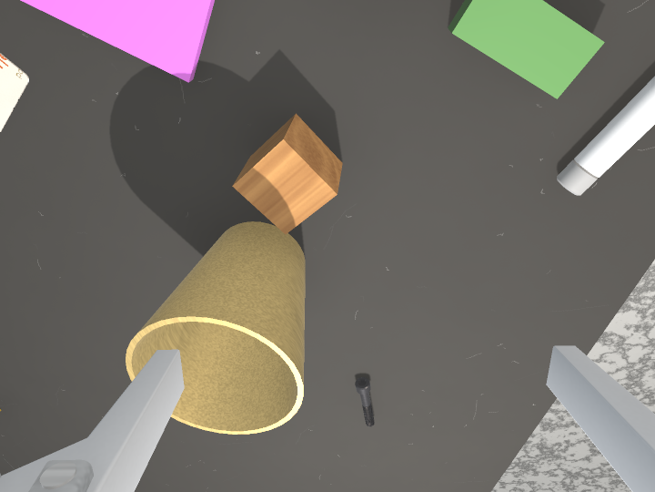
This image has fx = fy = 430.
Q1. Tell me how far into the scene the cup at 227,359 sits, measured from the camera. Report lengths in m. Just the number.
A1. 0.273

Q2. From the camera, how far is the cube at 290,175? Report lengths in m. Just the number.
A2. 0.218

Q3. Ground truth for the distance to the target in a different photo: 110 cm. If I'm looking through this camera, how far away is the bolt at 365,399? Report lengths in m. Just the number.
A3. 0.361

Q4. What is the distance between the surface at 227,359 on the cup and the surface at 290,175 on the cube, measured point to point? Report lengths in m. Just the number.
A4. 0.128

